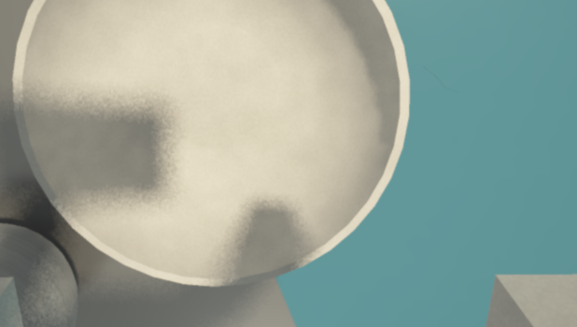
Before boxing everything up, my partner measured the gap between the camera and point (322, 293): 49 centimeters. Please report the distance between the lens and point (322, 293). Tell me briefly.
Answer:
Relative to the camera, point (322, 293) sits at a depth of 49 centimeters.
